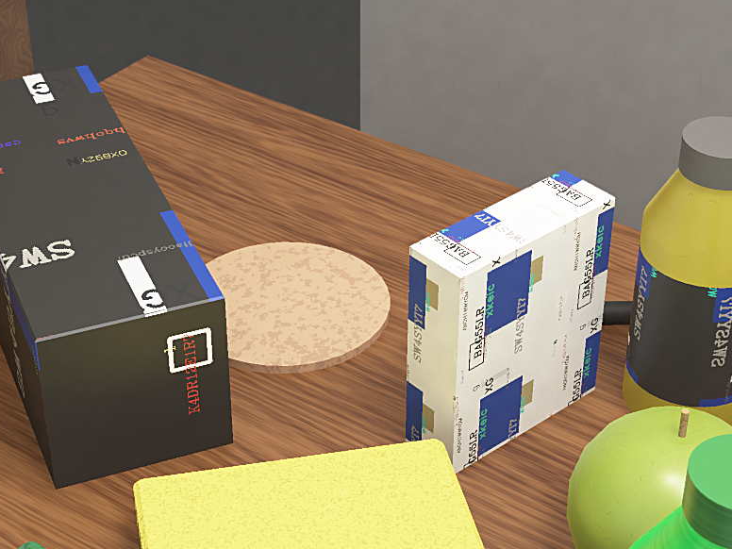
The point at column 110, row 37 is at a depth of 225.3 cm.
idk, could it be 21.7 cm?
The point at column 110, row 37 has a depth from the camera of 225.3 cm.
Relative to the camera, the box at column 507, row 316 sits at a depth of 59.2 cm.
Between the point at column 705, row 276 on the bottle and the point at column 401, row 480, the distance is 13.2 cm.
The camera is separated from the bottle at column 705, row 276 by 59.2 cm.
